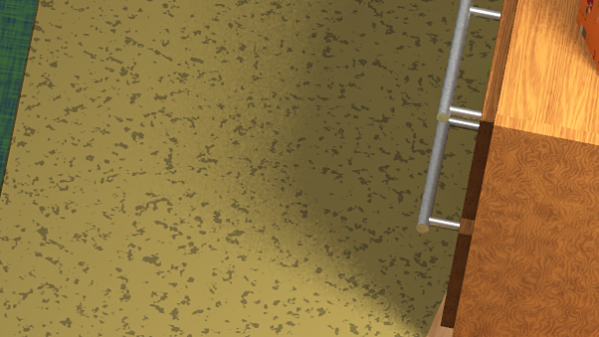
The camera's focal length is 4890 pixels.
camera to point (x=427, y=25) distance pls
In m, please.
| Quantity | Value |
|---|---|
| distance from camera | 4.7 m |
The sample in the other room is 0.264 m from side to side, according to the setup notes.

4.7 metres

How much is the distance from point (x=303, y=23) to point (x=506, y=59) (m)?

0.45 metres

